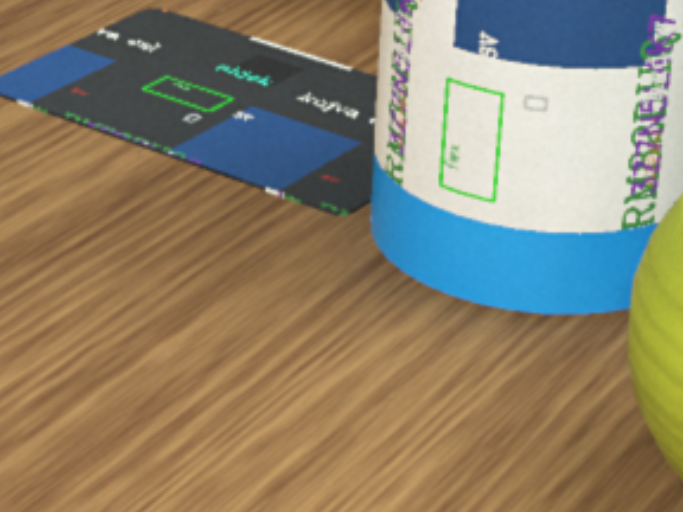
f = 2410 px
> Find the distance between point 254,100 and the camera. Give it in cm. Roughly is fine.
46 centimeters.
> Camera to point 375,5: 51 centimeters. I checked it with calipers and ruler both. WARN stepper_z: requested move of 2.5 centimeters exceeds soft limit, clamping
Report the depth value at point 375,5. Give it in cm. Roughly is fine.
51 centimeters.
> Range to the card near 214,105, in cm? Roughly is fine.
46 centimeters.
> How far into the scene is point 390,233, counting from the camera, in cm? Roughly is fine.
40 centimeters.
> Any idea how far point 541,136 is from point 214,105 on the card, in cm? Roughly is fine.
10 centimeters.
